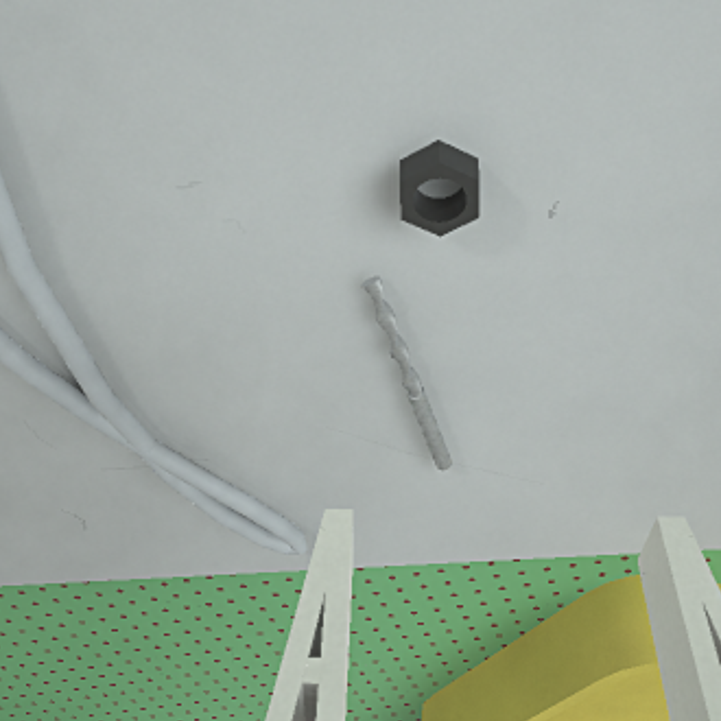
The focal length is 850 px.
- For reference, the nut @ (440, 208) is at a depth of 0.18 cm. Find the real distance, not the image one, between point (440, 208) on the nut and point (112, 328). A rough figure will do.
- 0.09 metres
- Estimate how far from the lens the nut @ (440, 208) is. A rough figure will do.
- That 0.18 cm doesn't fit this picture. I'd estimate 0.18 metres.
